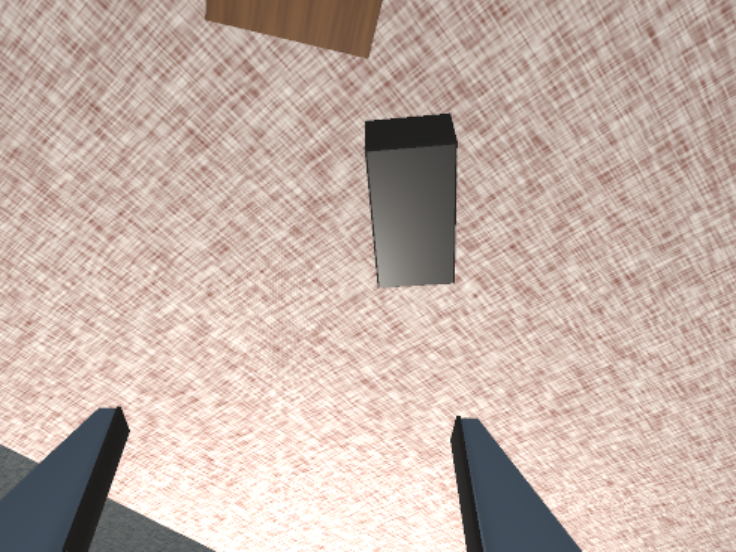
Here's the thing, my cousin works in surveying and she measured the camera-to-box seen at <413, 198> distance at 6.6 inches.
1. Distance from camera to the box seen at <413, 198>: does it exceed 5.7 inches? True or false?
True.
